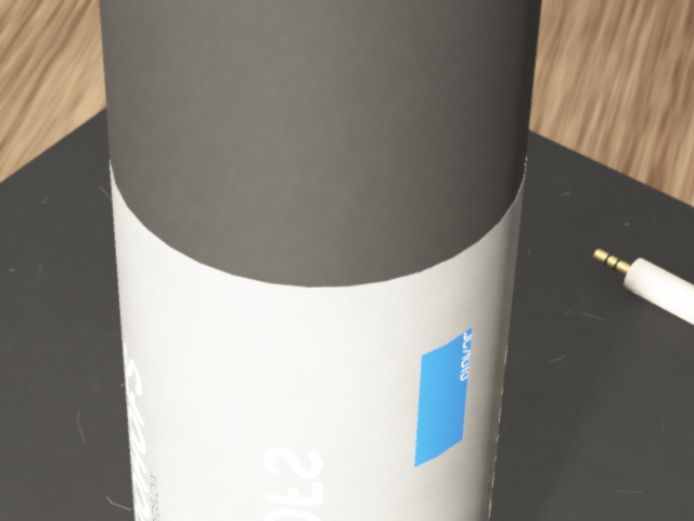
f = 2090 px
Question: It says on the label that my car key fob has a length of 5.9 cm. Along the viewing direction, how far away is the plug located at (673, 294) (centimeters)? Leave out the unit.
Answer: 62.6

